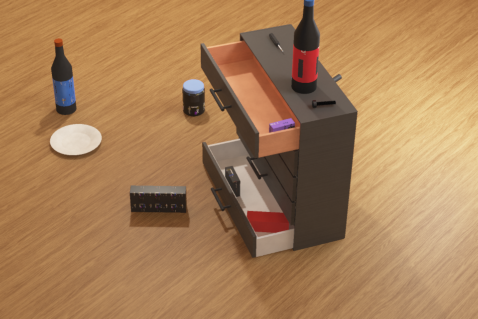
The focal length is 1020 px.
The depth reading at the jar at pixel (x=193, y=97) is 373cm.
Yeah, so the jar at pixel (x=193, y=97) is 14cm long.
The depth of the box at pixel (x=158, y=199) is 341cm.
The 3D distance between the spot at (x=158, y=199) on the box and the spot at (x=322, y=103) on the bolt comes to 71cm.
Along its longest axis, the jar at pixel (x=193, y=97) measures 14cm.
